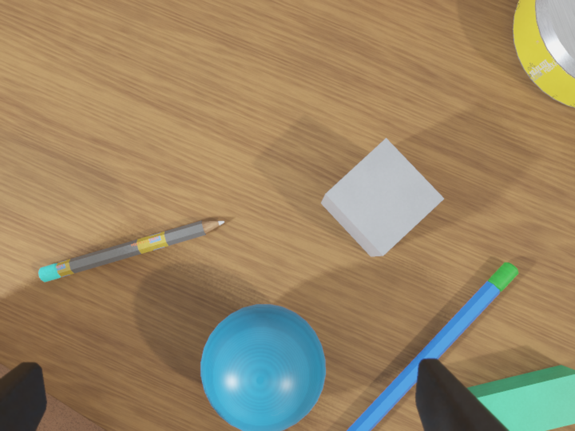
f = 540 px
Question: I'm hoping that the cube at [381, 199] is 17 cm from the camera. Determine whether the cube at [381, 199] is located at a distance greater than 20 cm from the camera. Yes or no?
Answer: Yes

